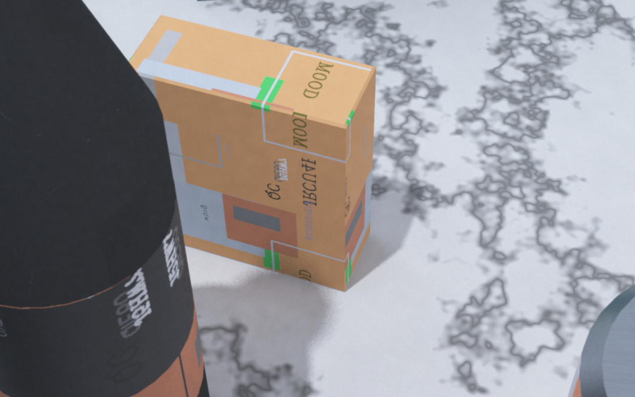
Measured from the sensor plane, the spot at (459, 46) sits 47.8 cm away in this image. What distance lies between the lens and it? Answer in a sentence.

The depth is 47.8 cm.

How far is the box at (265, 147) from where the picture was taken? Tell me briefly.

35.2 cm from the camera.

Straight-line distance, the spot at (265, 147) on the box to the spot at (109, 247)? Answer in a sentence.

I get 11.3 cm.

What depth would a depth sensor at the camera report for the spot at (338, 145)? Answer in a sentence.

The camera is 33.9 cm from the spot at (338, 145).

